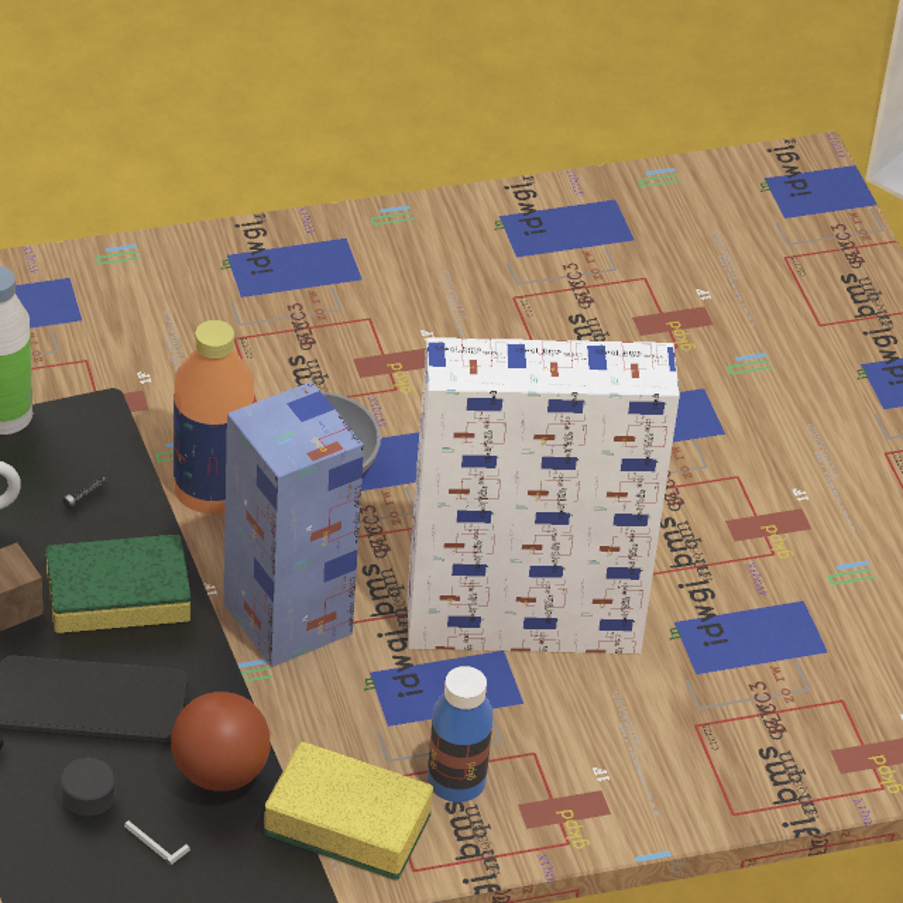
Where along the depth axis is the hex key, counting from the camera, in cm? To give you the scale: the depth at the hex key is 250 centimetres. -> 250 centimetres.
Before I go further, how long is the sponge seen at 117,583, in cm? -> ~11 centimetres.
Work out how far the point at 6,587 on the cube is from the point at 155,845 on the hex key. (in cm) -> ~25 centimetres.
